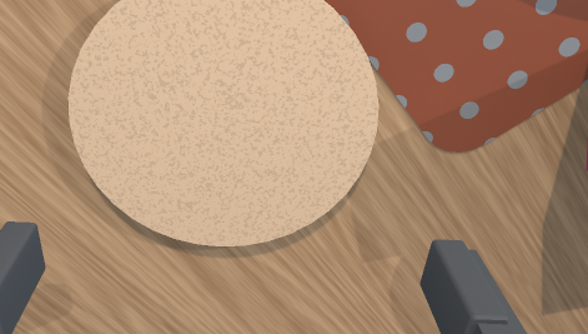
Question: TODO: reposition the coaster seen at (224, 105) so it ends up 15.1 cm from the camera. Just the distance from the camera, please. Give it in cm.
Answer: ~13.5cm

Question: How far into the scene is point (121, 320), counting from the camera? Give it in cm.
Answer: ~18.3cm

